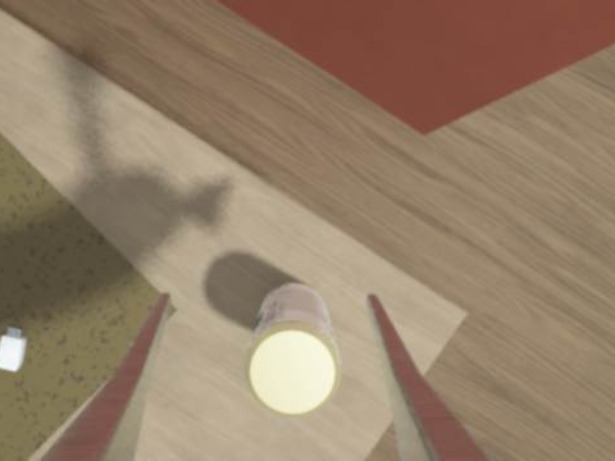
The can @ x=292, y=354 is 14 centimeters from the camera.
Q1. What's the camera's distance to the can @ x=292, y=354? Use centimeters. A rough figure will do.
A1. 14 centimeters

